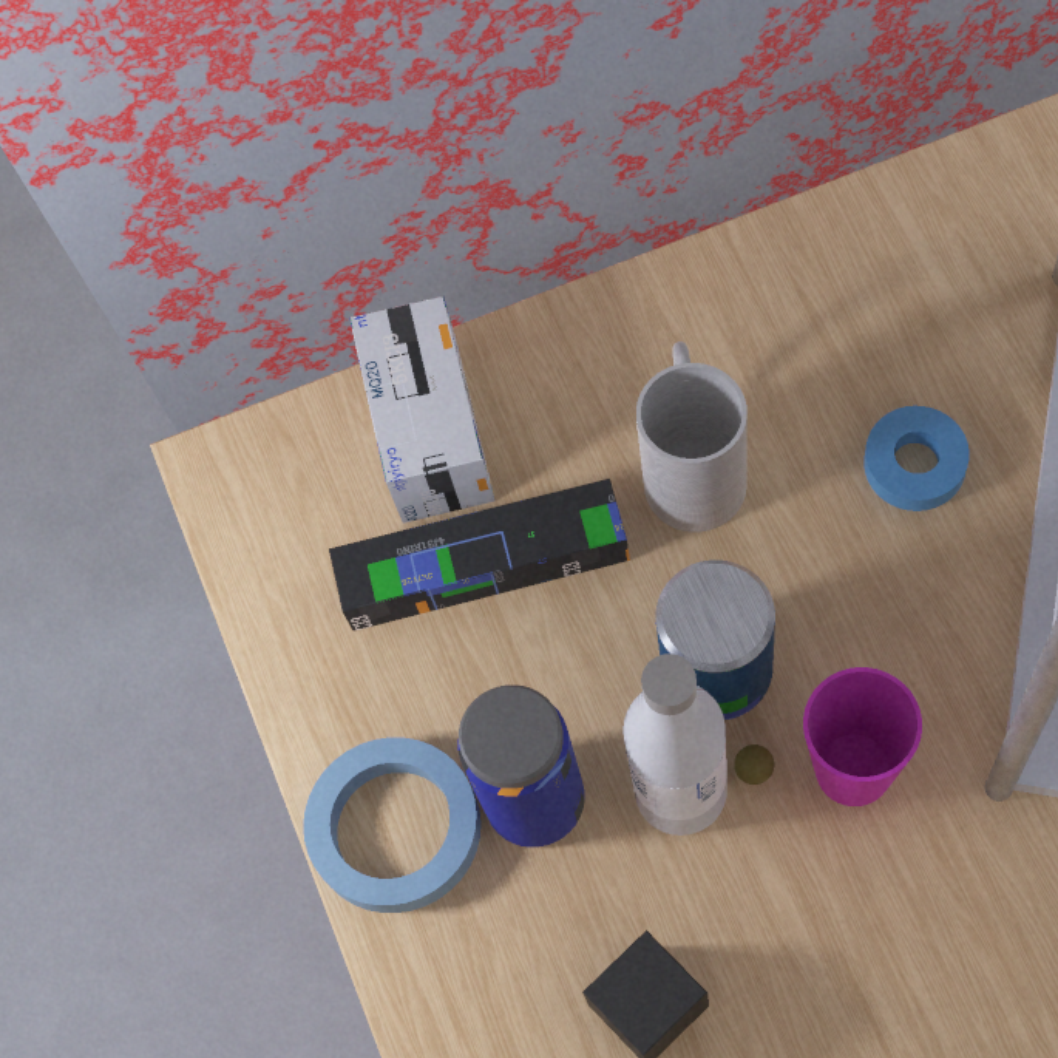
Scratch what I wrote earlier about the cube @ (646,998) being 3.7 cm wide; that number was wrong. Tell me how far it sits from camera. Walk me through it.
Actual span ≈ 5.9 cm
Opposite edges: (612, 963), (680, 1032)
Apparent span = √((680 − 612)² + (1032 − 963)²) = 97 px
Focal length ≈ 1990 px
Depth = focal length × actual span / apparent span = 1990 × 5.9 / 97 = 121.0 cm
